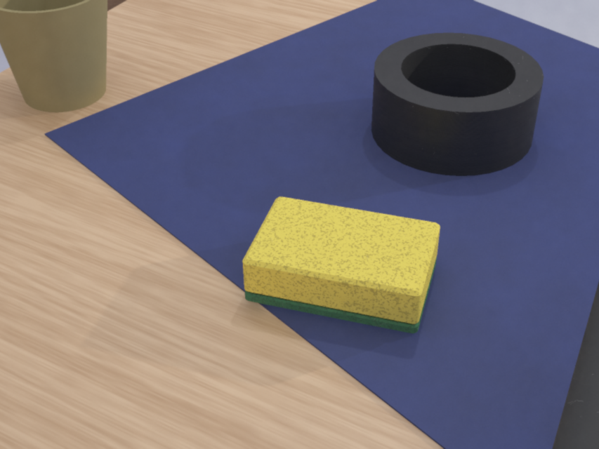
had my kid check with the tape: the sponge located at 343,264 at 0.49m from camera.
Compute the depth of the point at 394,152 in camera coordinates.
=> 0.63m from the camera.
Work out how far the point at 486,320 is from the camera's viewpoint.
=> The depth is 0.5m.
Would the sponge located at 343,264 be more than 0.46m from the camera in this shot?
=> Yes.
